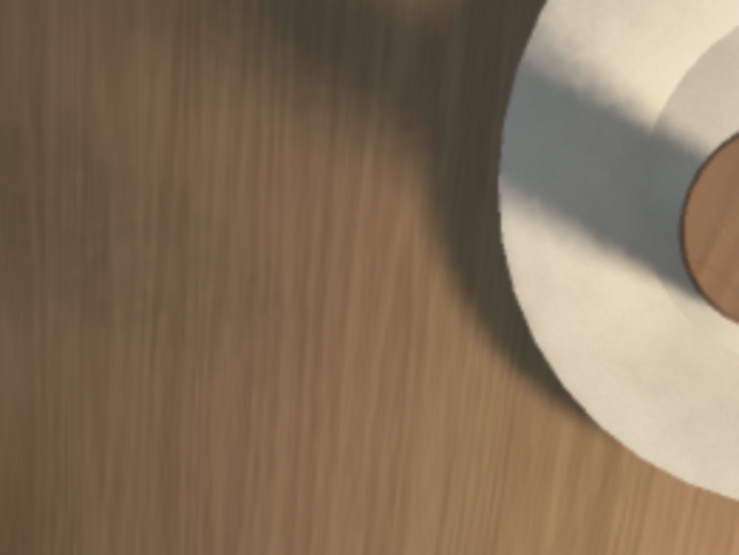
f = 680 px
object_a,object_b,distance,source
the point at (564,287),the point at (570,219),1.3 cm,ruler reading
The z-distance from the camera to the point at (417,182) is 15.8 cm.
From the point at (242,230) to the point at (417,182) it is 4.5 cm.
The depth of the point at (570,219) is 13.3 cm.
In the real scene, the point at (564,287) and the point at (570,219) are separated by 1.3 cm, point to point.
